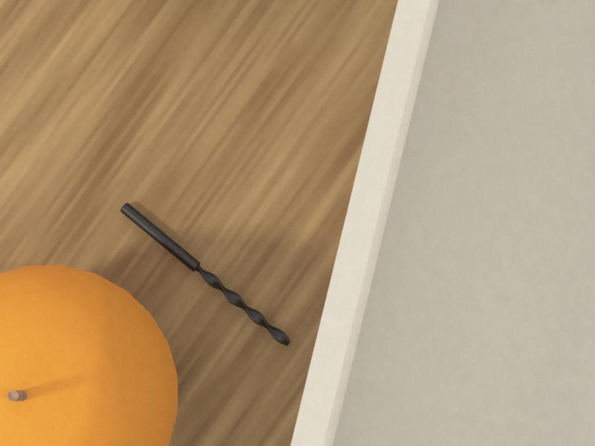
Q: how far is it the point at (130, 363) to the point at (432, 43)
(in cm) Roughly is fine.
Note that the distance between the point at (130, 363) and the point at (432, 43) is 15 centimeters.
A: You said it's 15 centimeters.
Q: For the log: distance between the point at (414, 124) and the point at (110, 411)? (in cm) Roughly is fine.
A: It comes to 14 centimeters.
